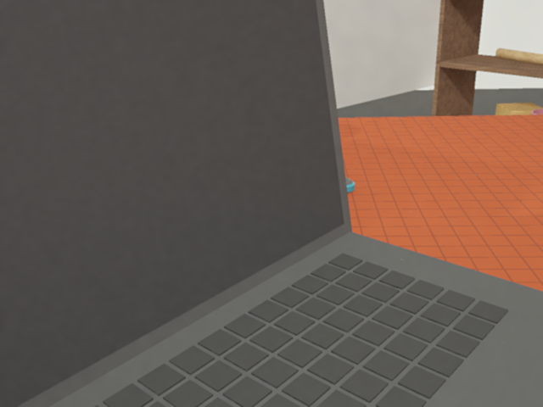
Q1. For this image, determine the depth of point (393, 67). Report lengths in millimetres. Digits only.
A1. 4477

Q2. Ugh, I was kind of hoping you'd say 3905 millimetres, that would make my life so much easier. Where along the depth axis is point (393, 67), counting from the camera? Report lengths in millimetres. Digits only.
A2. 4477

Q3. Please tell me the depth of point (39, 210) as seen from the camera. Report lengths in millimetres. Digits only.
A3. 251

